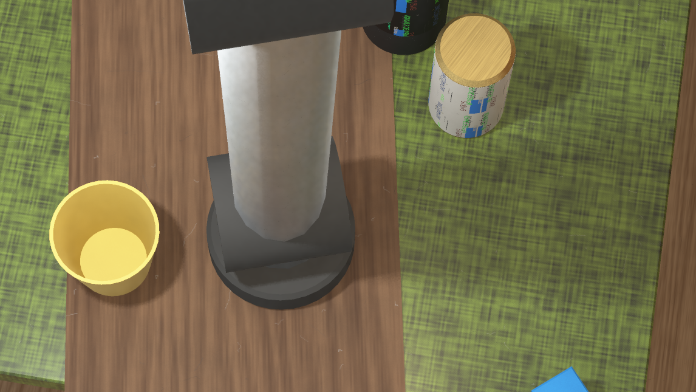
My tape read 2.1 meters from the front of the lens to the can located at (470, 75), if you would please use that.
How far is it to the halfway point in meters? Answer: 1.05
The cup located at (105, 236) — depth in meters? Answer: 2.19
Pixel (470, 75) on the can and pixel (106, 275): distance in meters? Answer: 0.46
